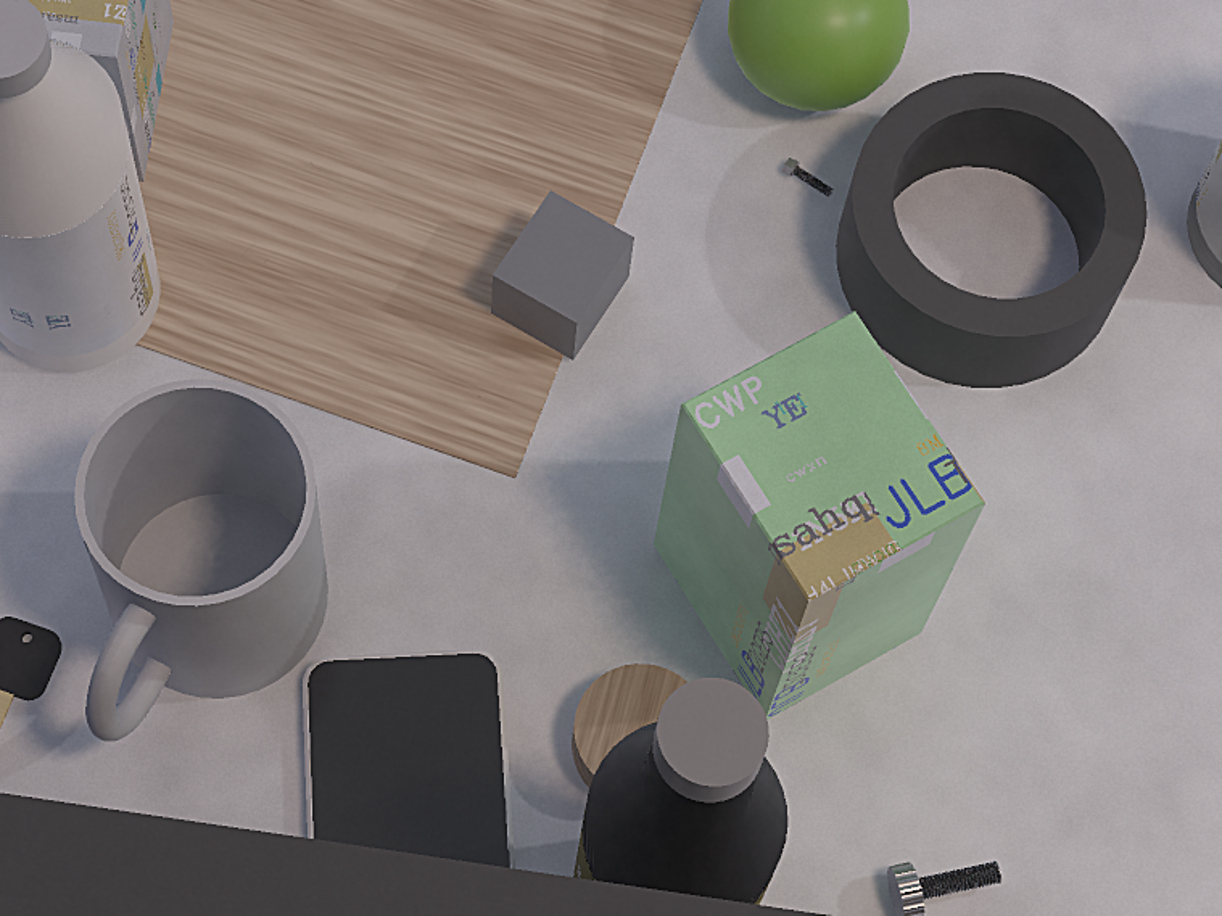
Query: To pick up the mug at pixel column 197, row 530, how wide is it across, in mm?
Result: 78 millimetres
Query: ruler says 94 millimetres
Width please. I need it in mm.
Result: 94 millimetres
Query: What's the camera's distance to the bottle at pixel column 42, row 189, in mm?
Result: 1135 millimetres
